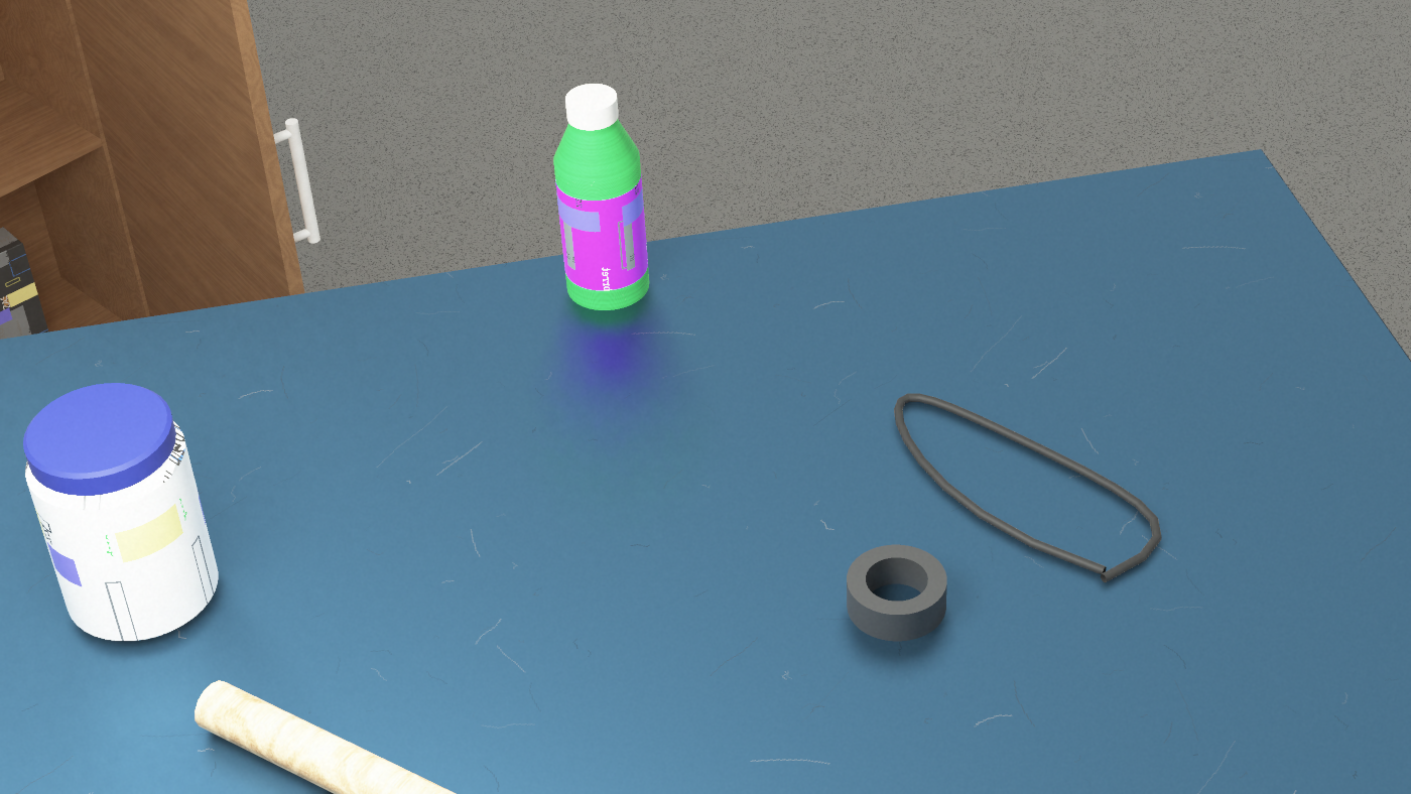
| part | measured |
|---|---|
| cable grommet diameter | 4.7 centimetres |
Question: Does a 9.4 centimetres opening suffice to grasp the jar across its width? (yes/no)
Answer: Yes.

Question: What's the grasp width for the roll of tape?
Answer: I'd put it at 5 centimetres.

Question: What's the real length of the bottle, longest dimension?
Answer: Estimated 14.2 centimetres.

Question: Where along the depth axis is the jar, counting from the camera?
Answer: 111.6 centimetres, roughly.

